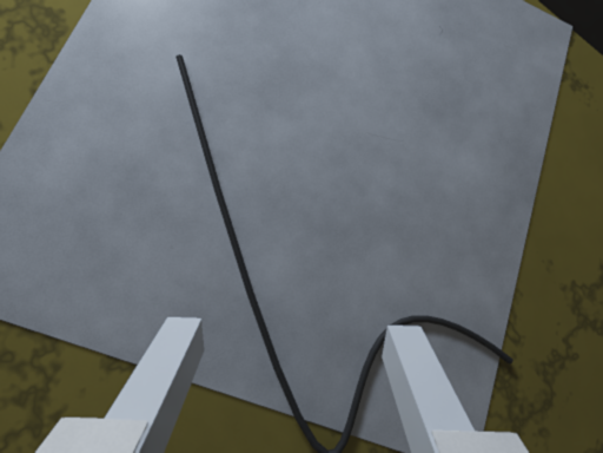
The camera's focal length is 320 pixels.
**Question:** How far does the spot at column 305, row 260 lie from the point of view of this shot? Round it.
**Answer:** It's about 7 inches away.

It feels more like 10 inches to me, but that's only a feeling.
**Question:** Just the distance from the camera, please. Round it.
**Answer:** 7 inches.

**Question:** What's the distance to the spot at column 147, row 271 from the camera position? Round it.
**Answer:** Around 7 inches.

